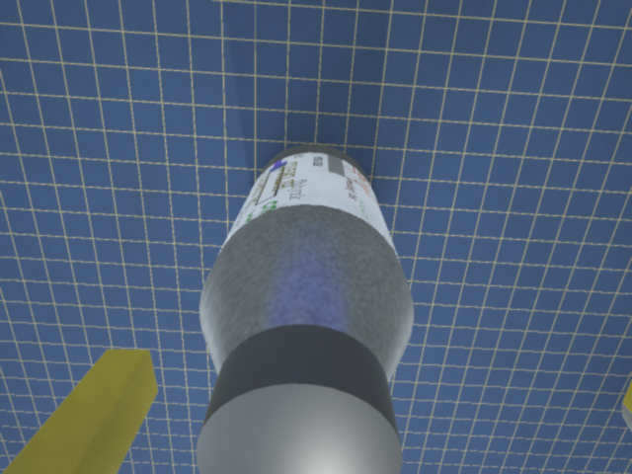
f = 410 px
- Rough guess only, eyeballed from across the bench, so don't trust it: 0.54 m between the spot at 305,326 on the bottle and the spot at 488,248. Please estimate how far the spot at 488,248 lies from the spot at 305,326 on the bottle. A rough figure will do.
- ~0.13 m
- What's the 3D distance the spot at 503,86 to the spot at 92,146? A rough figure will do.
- ~0.15 m
